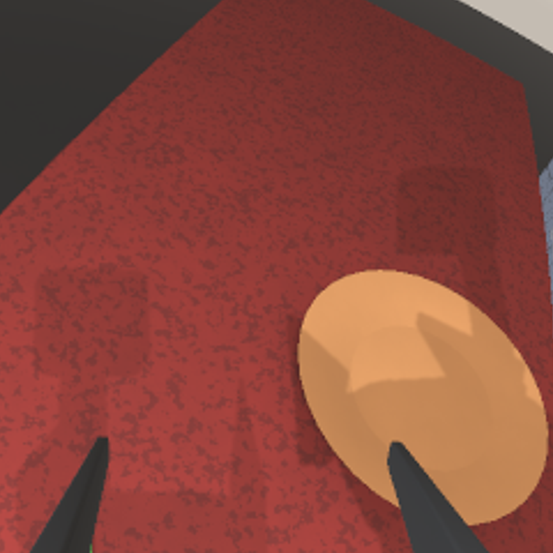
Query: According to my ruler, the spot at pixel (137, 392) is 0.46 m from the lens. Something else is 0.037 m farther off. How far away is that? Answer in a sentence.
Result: It works out to 0.497 m.
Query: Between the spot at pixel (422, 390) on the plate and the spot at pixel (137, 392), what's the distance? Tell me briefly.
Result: Straight line: 0.252 m.
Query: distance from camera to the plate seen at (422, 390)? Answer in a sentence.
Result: The camera is 0.561 m from the plate seen at (422, 390).
